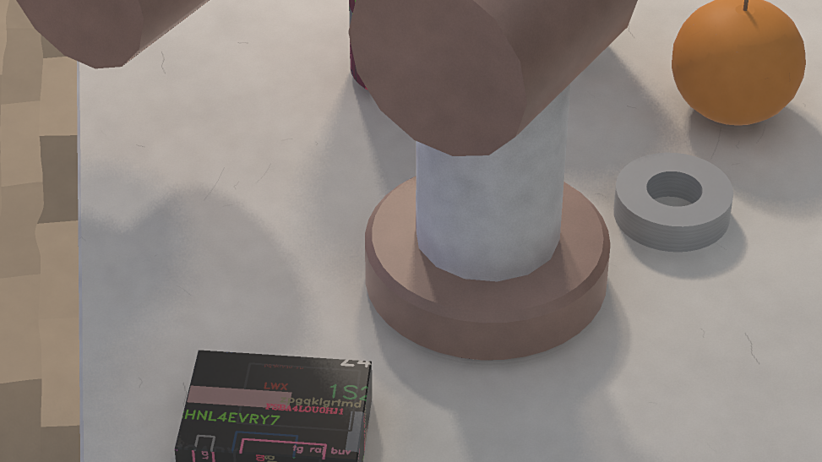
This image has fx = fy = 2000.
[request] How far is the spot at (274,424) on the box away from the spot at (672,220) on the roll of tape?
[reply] 273 millimeters
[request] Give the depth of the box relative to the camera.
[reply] 992 millimeters
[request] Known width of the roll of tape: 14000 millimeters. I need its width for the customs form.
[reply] That 14000 millimeters doesn't fit this picture. I'd estimate 66 millimeters.
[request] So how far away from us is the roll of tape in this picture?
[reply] 1123 millimeters
